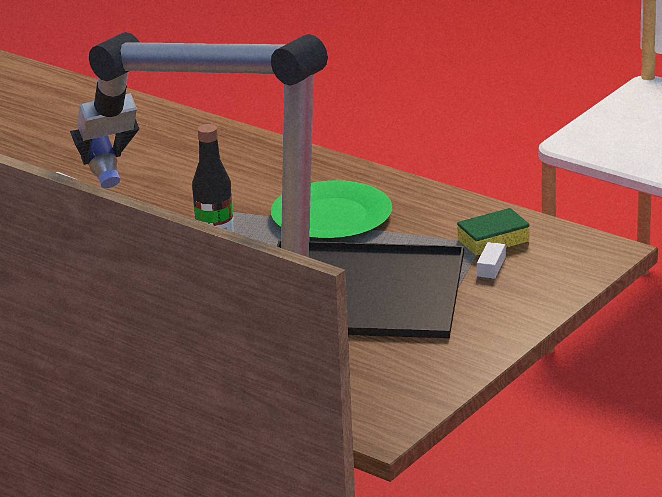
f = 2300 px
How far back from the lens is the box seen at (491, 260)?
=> Approximately 3.54 m.
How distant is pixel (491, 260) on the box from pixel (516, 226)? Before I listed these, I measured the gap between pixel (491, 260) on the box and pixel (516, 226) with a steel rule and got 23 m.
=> That 23 m doesn't fit this picture. I'd estimate 0.1 m.
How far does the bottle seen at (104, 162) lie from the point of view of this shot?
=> Approximately 3.38 m.
